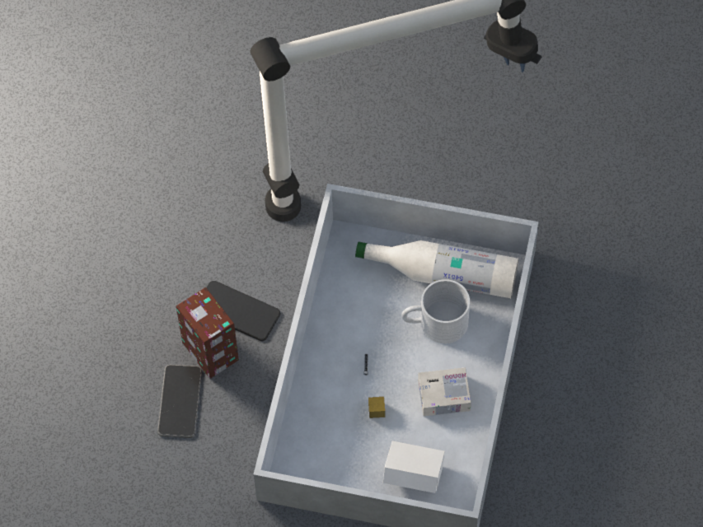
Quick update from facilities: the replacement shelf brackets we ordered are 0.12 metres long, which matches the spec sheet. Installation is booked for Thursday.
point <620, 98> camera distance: 4.62 metres.
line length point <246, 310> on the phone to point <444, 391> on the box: 0.41 metres.
